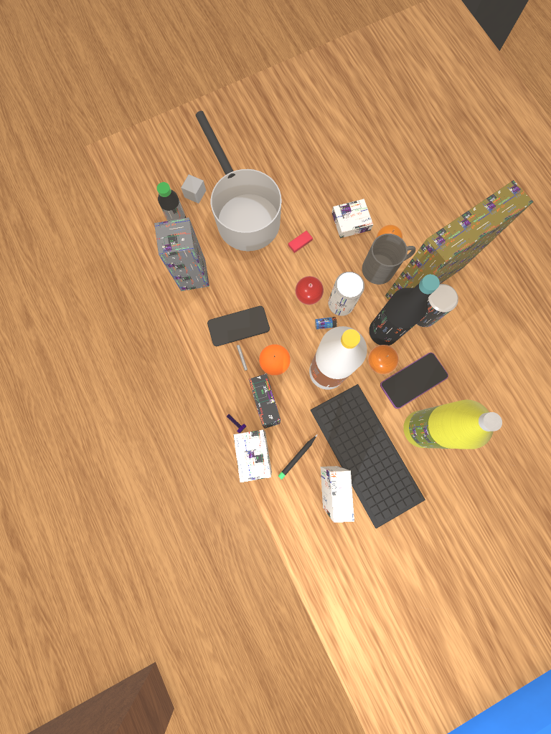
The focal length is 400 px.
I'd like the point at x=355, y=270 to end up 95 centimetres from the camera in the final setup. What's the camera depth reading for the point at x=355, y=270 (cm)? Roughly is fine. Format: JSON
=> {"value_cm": 101}
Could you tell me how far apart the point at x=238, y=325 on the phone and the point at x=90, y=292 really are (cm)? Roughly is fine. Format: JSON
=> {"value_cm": 120}
